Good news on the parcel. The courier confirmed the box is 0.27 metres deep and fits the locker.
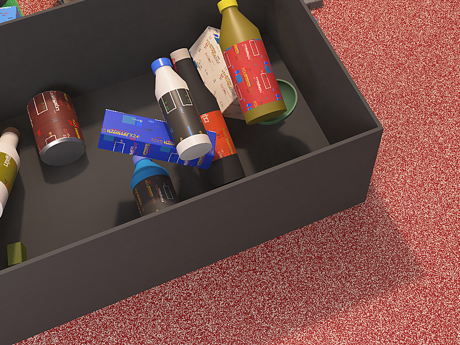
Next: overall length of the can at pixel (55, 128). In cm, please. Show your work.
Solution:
Distance from the camera ≈ 108.9 cm
Edge pixels: (46, 91), (66, 163)
Size in pixels = √((66 - 46)² + (163 - 91)²) = 75 px
Focal length ≈ 650 px
Real size = distance from the camera · size in pixels / focal length = 108.9 · 75 / 650 = 12.6 cm
